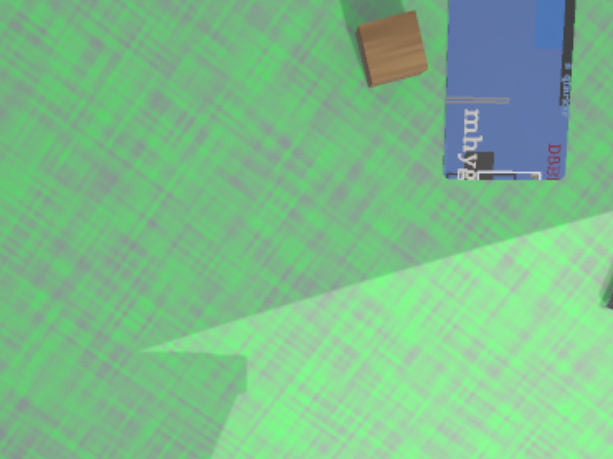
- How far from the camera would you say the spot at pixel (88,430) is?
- 32.7cm.
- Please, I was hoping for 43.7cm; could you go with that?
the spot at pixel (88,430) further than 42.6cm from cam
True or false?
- false
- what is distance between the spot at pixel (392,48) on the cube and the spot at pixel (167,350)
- The distance is about 16.5cm.
